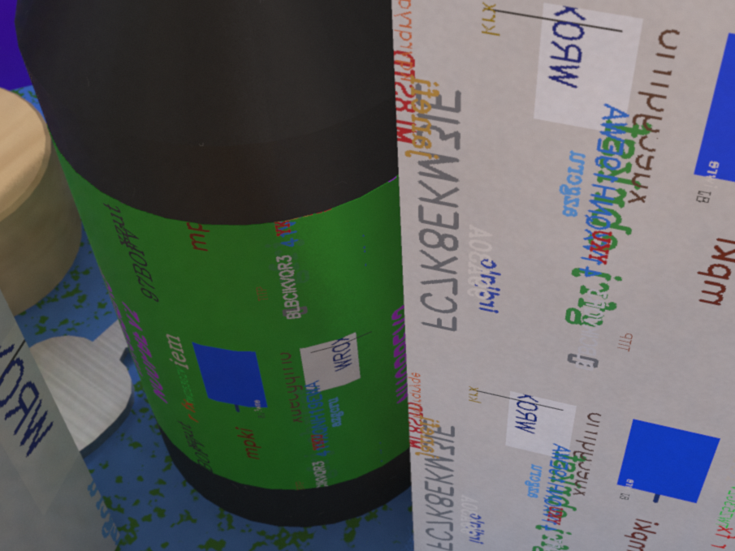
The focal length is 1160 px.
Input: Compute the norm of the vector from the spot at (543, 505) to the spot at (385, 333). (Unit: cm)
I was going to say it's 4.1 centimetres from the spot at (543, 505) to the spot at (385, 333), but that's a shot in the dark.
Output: 3.6 centimetres
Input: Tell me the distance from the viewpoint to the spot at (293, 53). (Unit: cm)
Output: 13.8 centimetres
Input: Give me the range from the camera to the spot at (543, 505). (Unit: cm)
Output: 17.8 centimetres
